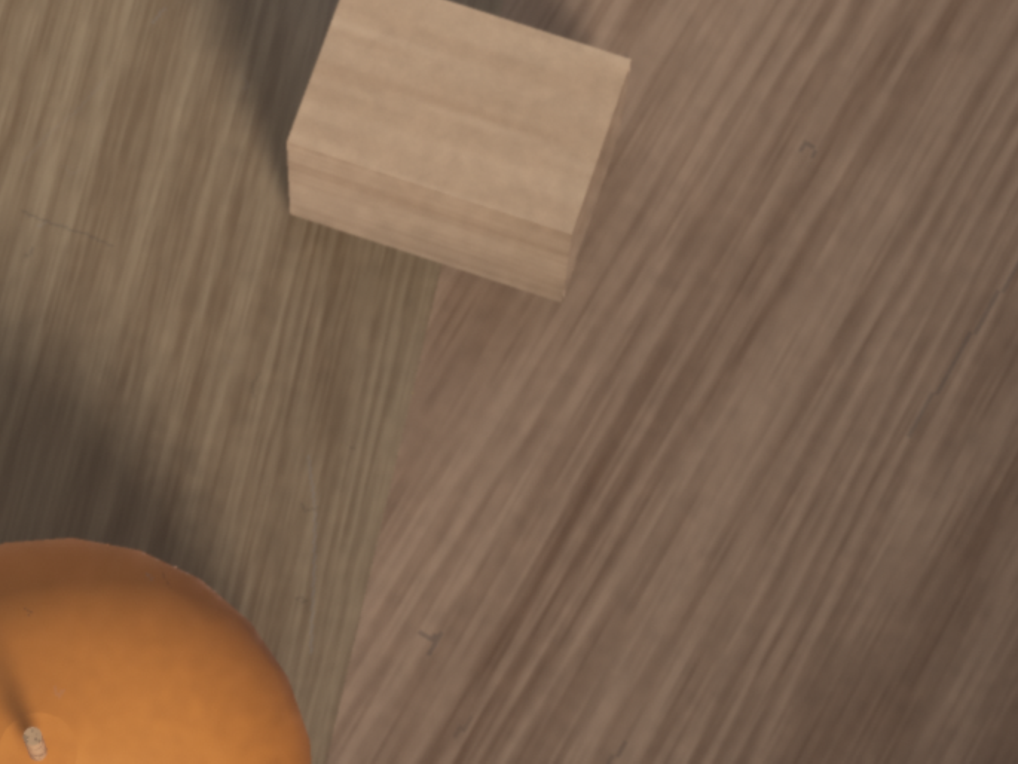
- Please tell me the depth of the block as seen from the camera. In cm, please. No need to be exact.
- 66 cm
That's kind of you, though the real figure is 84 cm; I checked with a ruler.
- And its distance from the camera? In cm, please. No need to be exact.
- 84 cm
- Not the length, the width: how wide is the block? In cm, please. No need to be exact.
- 6 cm
